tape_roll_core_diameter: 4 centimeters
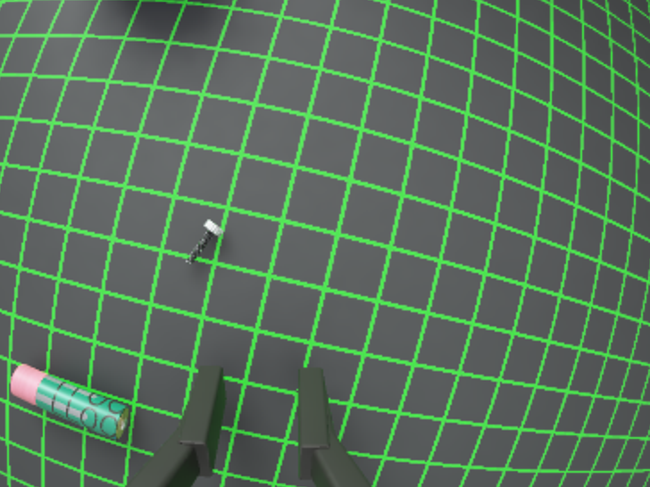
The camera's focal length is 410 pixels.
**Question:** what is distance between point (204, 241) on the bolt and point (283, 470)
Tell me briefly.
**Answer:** Around 10 centimeters.

